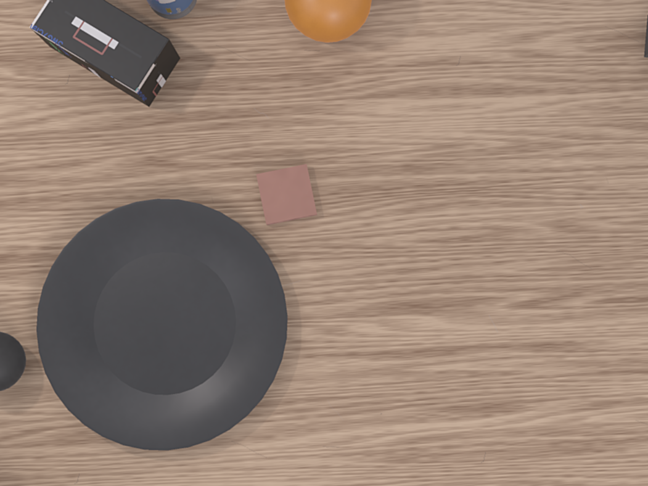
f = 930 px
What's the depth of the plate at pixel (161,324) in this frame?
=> 35.5 in
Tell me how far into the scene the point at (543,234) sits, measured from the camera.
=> 35.8 in
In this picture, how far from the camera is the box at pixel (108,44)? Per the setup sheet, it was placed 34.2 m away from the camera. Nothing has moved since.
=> About 34.2 in, going by the photo. Is 34.2 m a typo?
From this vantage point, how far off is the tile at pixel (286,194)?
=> 35.7 in
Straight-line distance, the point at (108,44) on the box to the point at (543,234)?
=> 17.8 in
